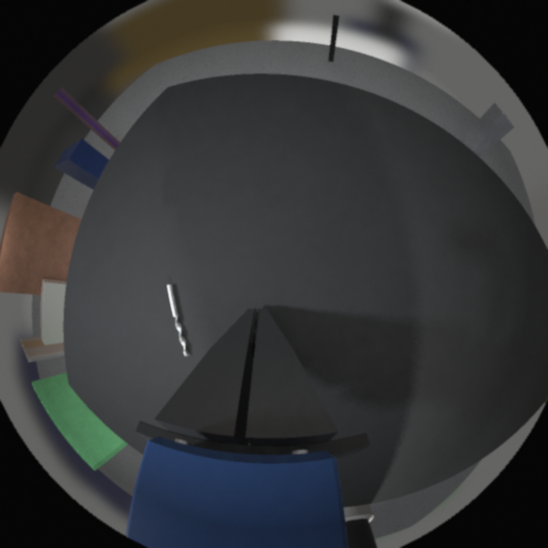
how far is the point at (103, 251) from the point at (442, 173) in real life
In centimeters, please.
38.1 centimetres
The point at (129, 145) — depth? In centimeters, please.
15.9 centimetres
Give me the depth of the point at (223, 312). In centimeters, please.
12.6 centimetres
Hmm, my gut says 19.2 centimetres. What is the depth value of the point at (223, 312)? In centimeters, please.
12.6 centimetres
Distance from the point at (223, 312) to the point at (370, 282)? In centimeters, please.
10.6 centimetres
